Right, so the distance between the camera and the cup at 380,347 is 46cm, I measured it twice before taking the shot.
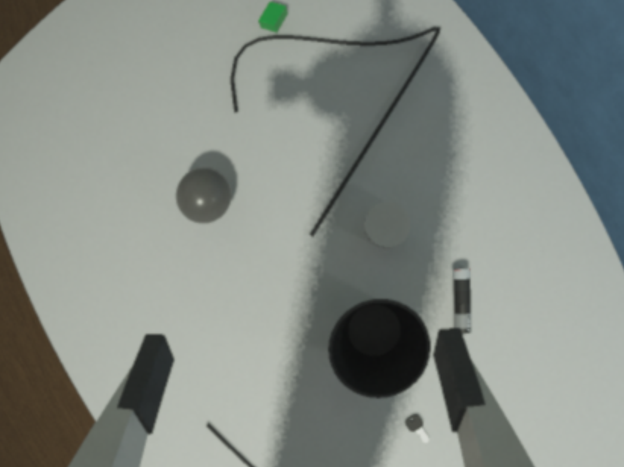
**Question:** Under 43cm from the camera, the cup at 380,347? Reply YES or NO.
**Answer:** NO

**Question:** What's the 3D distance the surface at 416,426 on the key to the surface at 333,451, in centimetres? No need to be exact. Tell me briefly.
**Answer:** It comes to 11cm.

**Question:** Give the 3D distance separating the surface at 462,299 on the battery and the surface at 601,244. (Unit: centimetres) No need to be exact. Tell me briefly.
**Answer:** Straight line: 21cm.

